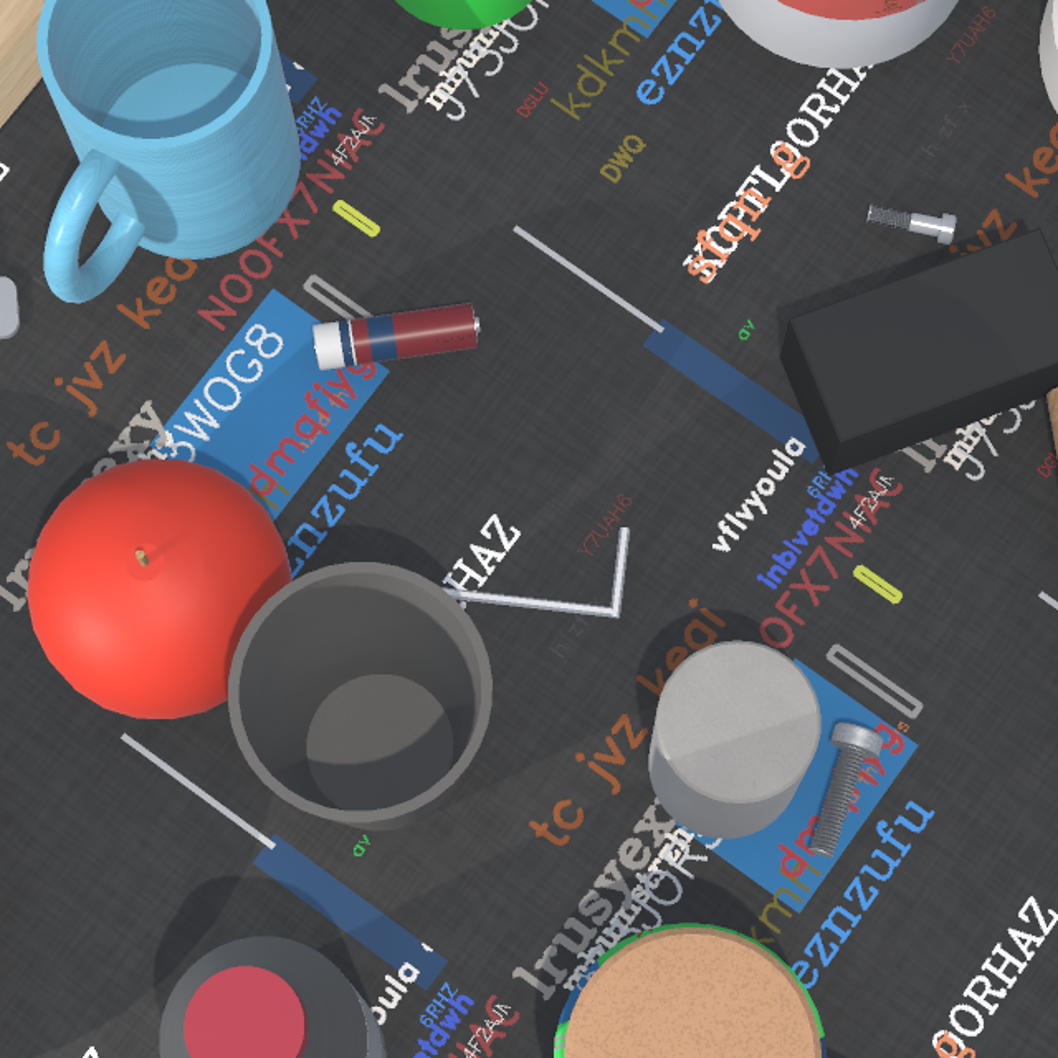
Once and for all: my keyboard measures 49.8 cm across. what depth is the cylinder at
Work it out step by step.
True size ≈ 4.5 cm
Opposite edges: (658, 702), (803, 775)
Size in the image = √((803 - 658)² + (775 - 702)²) = 162 px
Focal length ≈ 3050 px
Depth = focal length · true size / size in the image = 3050 · 4.5 / 162 = 84.7 cm
